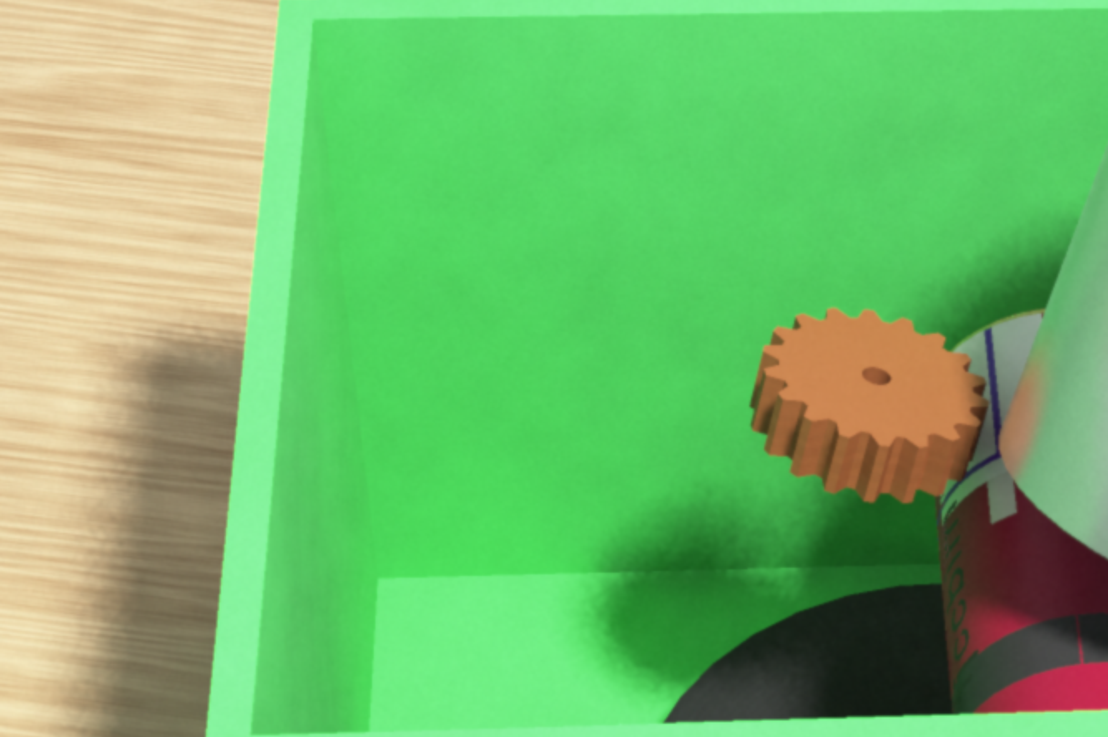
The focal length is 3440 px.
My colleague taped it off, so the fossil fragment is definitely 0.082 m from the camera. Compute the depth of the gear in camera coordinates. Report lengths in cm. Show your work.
Actual span ≈ 4.5 cm
Edge pixels: (755, 378), (980, 432)
Apparent span = √((980 − 755)² + (432 − 378)²) = 231 px
Distance from the camera = focal length × actual span ÷ apparent span = 3440 × 4.5 ÷ 231 = 67.0 cm
